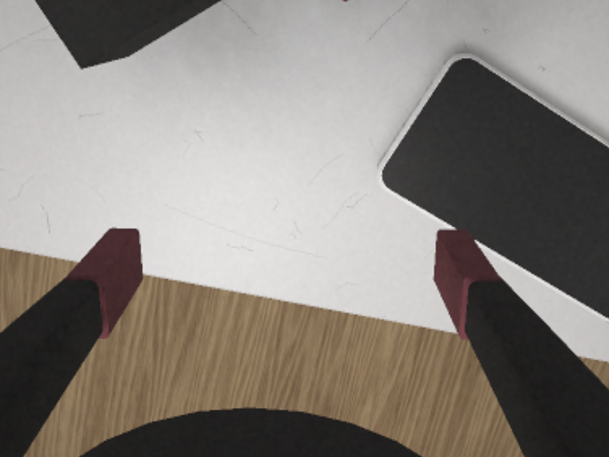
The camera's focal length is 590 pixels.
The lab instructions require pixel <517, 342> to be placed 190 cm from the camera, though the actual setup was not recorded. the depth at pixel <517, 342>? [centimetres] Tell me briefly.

Measured from the camera, pixel <517, 342> is 11.9 cm away.

